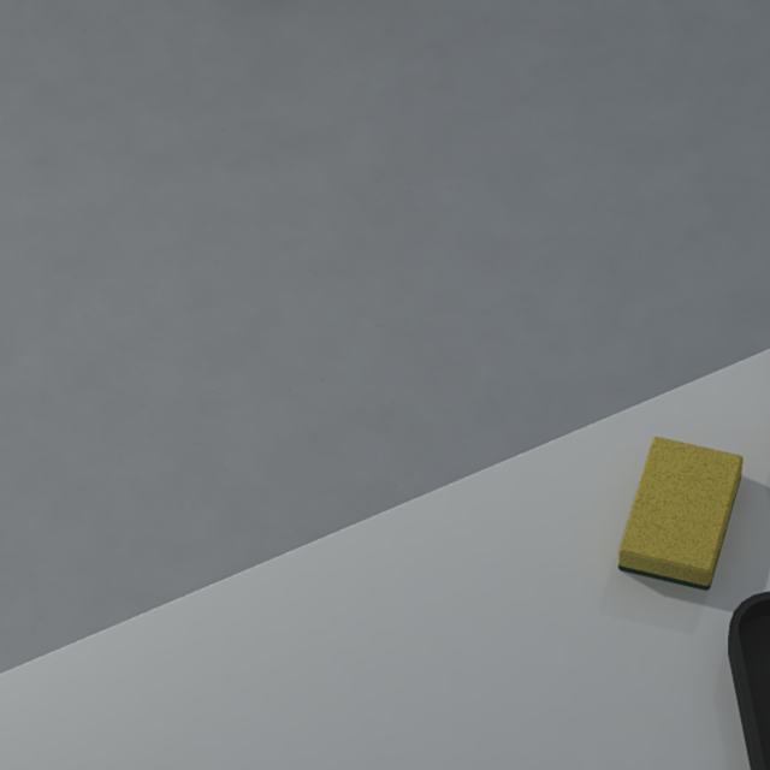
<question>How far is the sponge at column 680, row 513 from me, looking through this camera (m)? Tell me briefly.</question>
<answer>The sponge at column 680, row 513 is at a depth of 2.21 metres.</answer>
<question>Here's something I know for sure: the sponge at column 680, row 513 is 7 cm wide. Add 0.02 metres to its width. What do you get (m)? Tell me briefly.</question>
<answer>Going by the figure you gave, it's 0.09 metres.</answer>
